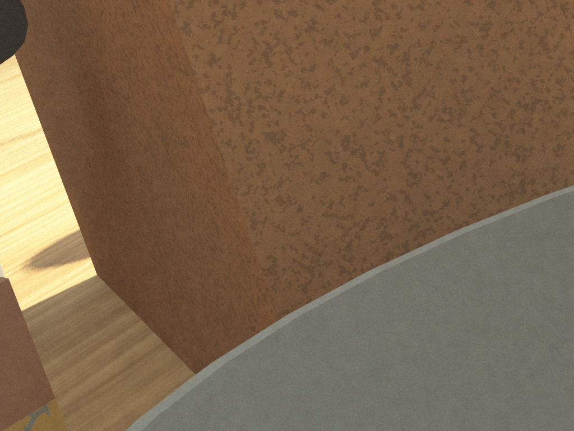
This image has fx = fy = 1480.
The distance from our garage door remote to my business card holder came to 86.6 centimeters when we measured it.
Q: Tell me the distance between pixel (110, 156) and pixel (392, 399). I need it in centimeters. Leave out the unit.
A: 21.3
